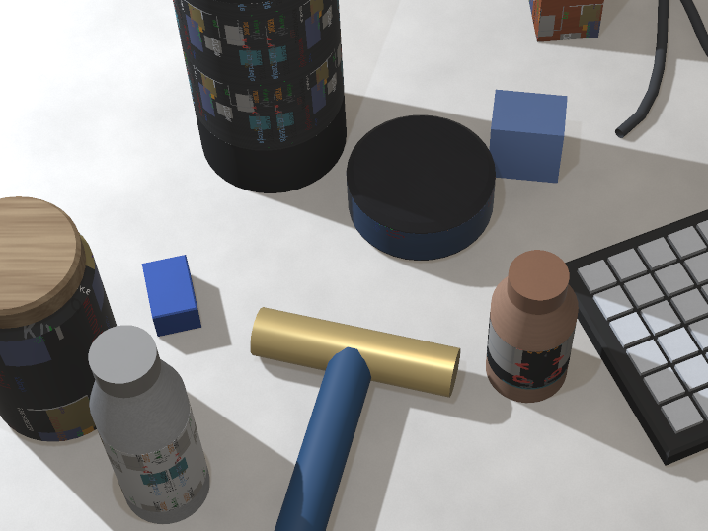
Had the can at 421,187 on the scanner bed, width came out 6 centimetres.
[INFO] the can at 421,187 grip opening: 6 centimetres
